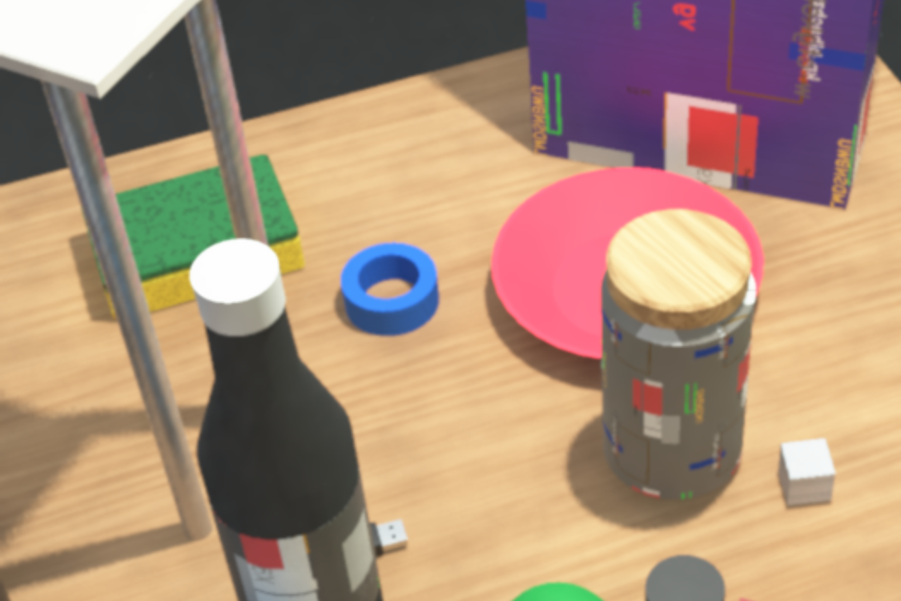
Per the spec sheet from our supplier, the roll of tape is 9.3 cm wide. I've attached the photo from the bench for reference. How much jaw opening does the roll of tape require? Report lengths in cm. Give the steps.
Real size = 9.3 cm (from the question)
Answer: 9.3 cm
